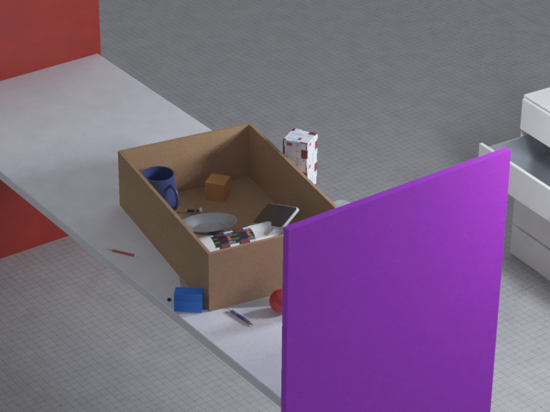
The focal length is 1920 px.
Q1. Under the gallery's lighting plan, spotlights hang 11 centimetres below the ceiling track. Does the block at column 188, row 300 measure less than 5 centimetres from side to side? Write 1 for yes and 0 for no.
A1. 0

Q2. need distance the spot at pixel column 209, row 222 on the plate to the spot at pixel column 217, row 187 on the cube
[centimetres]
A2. About 24 centimetres

